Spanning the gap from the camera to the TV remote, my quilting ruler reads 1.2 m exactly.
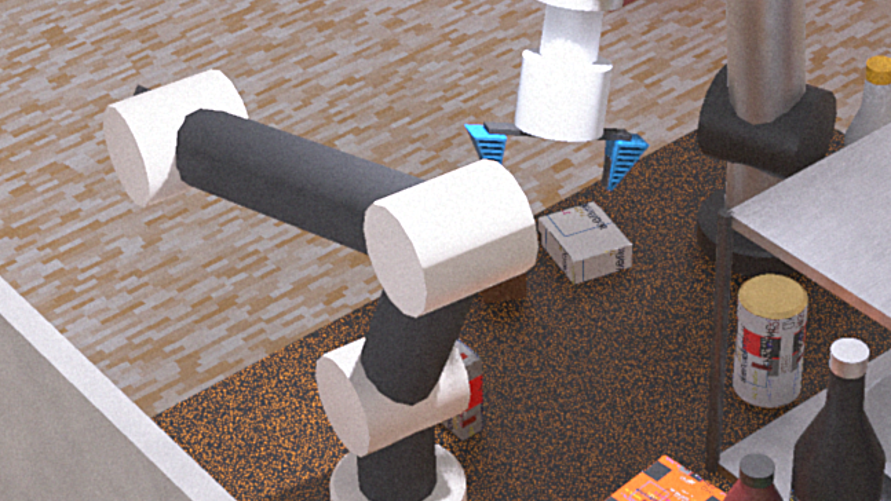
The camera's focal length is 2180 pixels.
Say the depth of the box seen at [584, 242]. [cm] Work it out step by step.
True size ~ 7.8 cm
Edges: (550, 253), (620, 231)
Apparent size = sqrt((620 - 550)**2 + (253 - 231)**2) = 73 px
Depth = focal length * true size / apparent size = 2180 * 7.8 / 73 = 232.9 cm
